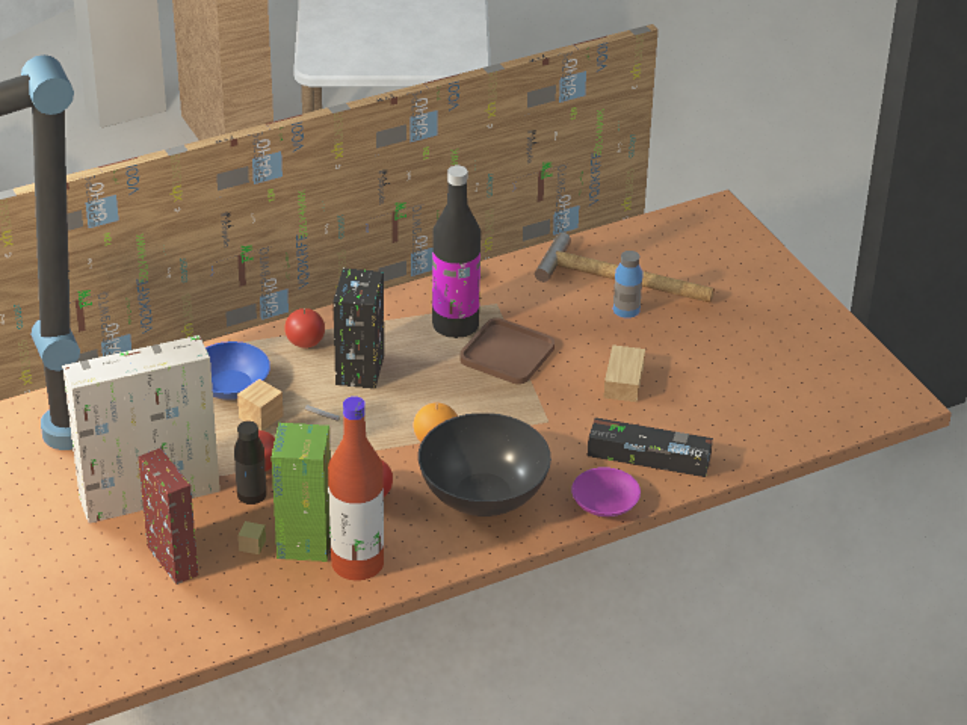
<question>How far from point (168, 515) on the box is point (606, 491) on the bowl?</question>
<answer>67 centimeters</answer>
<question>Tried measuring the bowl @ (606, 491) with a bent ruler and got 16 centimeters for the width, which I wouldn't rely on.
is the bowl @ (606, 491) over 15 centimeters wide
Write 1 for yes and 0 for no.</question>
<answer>0</answer>
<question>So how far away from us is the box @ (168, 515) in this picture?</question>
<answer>325 centimeters</answer>
